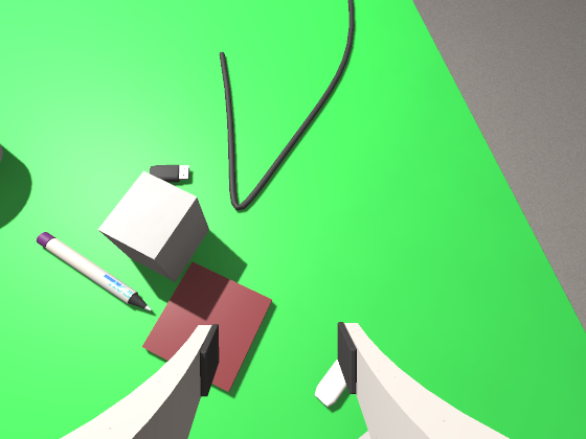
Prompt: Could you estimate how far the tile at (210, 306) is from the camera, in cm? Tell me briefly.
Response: Roughly 30.4 centimeters from the viewpoint.

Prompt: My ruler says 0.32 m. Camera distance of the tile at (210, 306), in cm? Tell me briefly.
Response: Based on your figure, 32 centimeters.

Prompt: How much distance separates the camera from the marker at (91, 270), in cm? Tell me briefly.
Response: The depth is 32.1 centimeters.

